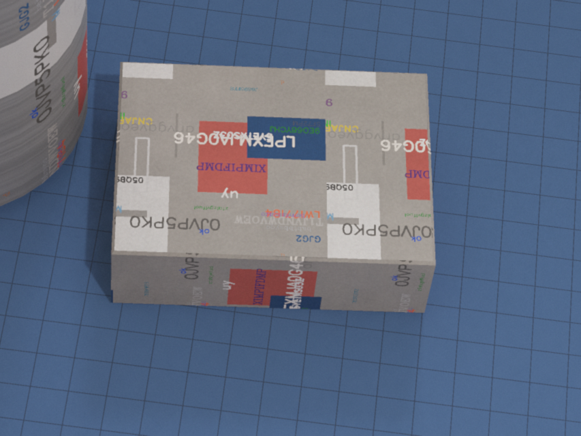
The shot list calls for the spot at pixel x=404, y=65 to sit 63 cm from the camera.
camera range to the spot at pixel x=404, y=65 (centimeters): 68
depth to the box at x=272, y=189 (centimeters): 62
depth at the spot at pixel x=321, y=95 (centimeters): 64
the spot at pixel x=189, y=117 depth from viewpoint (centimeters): 63
